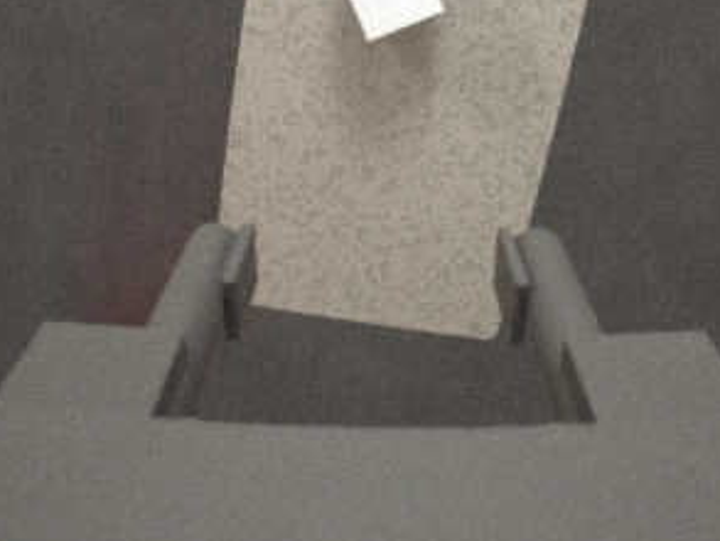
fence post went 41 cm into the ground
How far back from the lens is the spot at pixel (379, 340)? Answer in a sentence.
The distance from the camera to the spot at pixel (379, 340) is 54.3 cm.
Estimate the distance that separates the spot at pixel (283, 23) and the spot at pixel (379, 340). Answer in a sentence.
The vector from the spot at pixel (283, 23) to the spot at pixel (379, 340) has a length of 23.1 cm.
